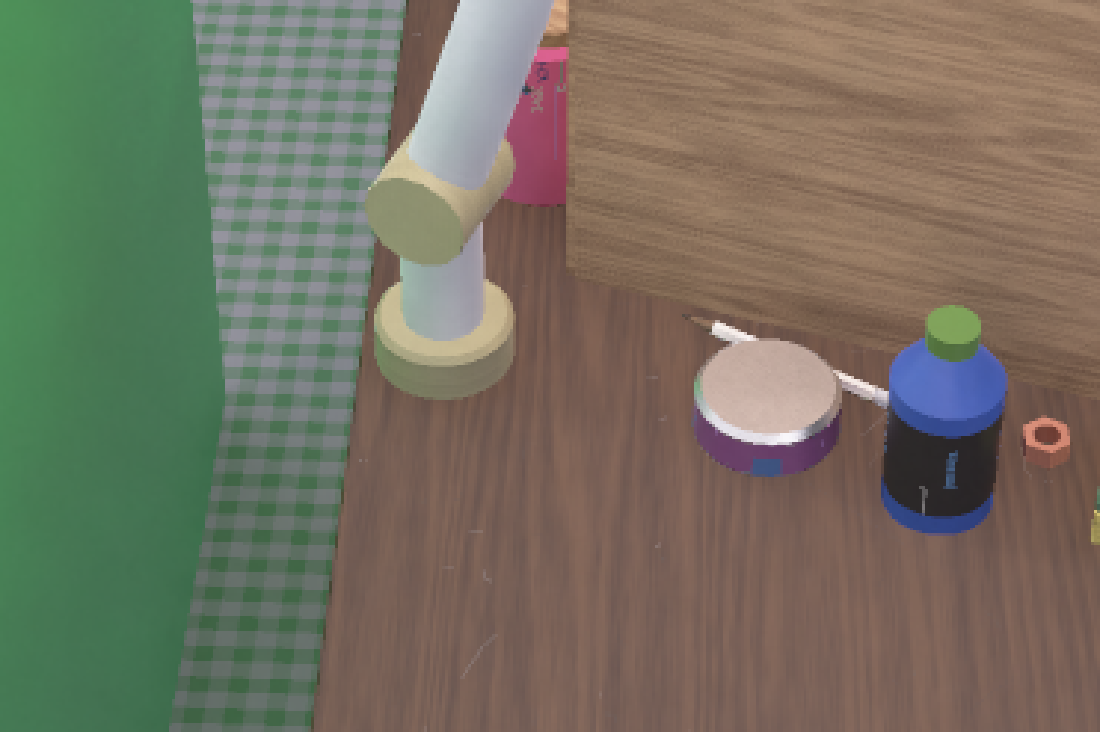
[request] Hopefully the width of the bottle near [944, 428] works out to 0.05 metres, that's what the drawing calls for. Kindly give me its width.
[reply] roughly 0.06 metres
